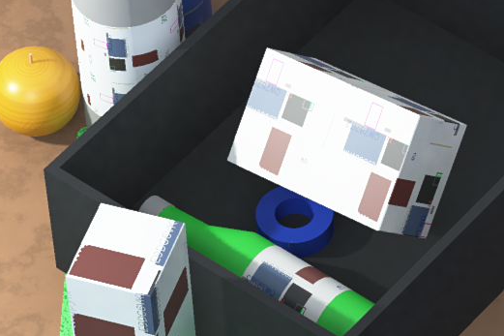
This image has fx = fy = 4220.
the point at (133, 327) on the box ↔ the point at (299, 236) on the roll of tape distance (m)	0.26
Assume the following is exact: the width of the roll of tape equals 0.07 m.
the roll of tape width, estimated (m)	0.07
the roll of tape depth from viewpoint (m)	3.6
